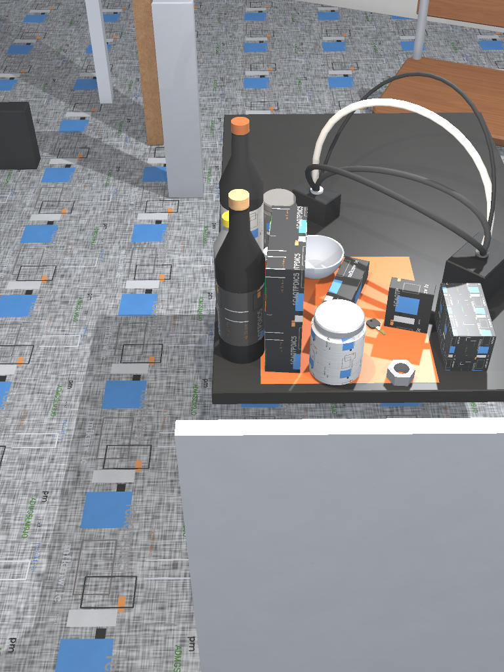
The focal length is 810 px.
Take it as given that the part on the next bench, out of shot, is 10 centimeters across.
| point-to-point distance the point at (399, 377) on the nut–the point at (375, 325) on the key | 14 centimeters |
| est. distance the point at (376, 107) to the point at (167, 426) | 108 centimeters |
